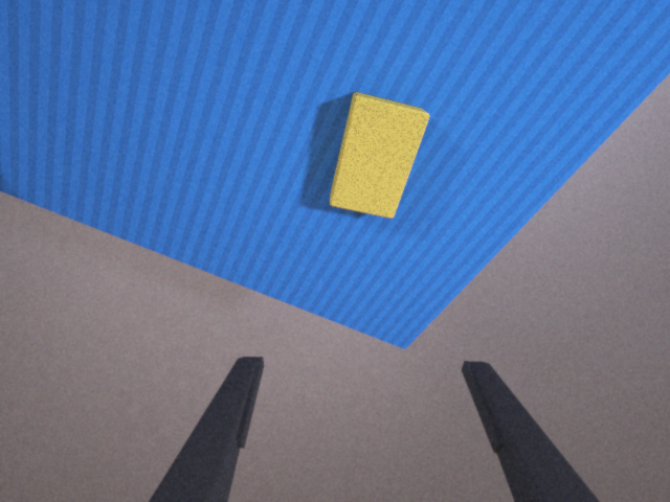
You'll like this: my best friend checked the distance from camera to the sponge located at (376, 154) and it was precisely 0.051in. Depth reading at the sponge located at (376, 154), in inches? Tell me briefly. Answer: Roughly 13in. The 0.051in figure must have the wrong number or unit.
